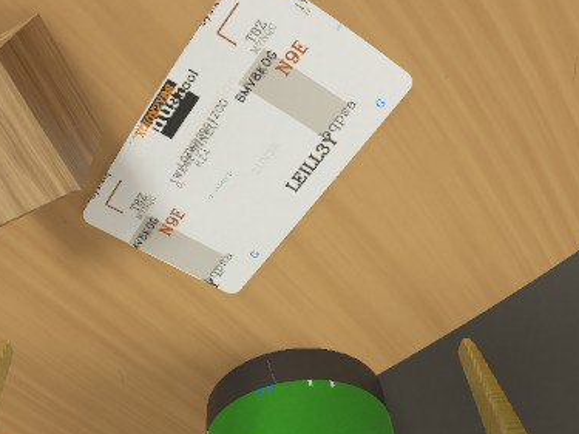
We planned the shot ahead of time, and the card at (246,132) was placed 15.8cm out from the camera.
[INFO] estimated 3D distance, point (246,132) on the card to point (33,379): 12.4cm.
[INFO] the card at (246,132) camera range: 15.8cm.
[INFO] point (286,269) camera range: 18.5cm.
